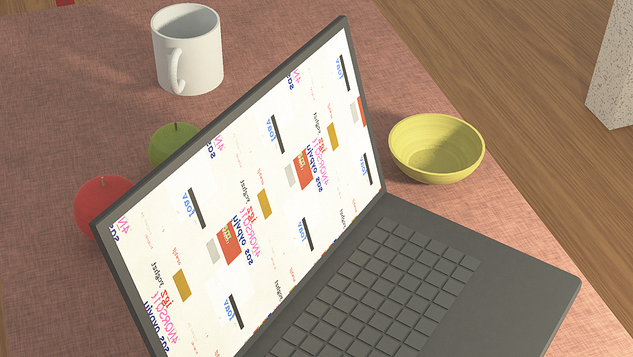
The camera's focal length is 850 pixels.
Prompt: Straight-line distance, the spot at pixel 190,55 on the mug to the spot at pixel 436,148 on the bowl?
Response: As the crow flies, the spot at pixel 190,55 on the mug to the spot at pixel 436,148 on the bowl is 313 mm.

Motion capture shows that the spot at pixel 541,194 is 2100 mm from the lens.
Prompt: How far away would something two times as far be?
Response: Going by the figure you gave, it's 4200 mm.

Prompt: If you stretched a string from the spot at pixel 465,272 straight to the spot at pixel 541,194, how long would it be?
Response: The distance from the spot at pixel 465,272 to the spot at pixel 541,194 is 1338 mm.

